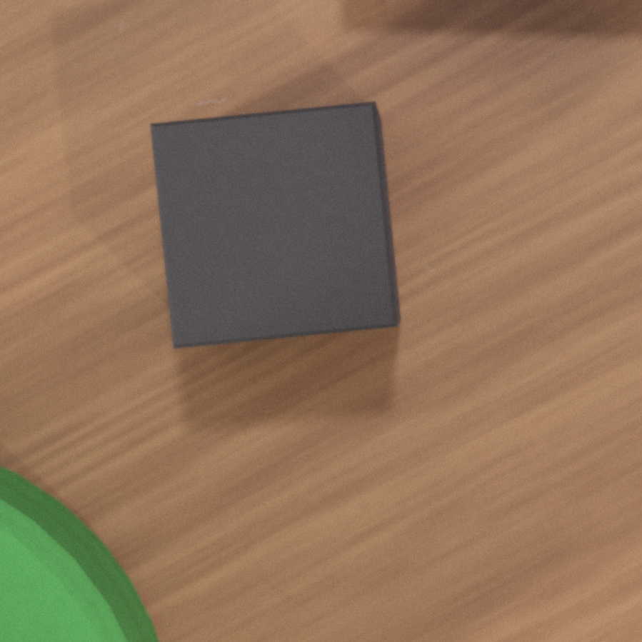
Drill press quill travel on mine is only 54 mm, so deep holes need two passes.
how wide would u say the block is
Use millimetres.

It's about 44 mm across.

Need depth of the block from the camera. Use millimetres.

342 mm or so.

